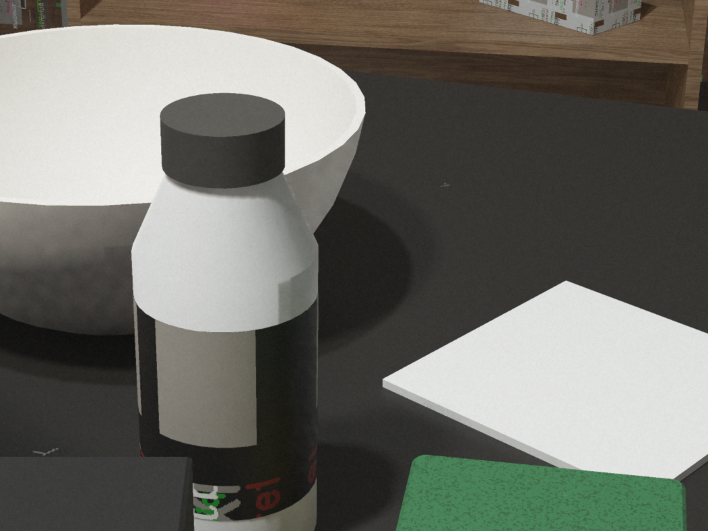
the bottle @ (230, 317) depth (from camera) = 40 centimetres
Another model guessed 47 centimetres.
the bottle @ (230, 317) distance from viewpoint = 40 centimetres
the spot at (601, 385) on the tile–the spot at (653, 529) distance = 12 centimetres
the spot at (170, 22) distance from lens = 160 centimetres
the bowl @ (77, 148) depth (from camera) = 63 centimetres
